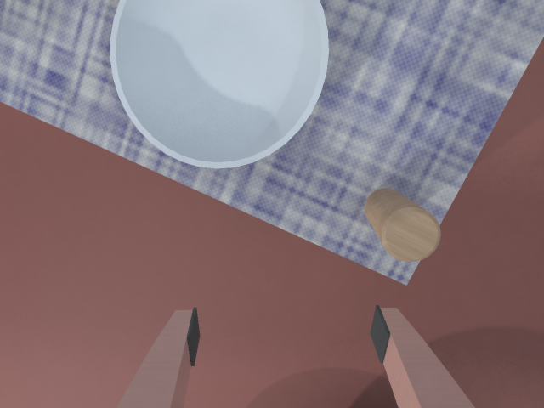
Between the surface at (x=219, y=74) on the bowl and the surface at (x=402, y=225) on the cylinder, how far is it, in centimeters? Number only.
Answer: 12
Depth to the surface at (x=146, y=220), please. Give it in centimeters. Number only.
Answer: 20.8
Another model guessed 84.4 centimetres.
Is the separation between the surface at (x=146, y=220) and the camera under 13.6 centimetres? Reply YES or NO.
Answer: NO.
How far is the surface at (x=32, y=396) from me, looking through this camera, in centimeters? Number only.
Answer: 24.3
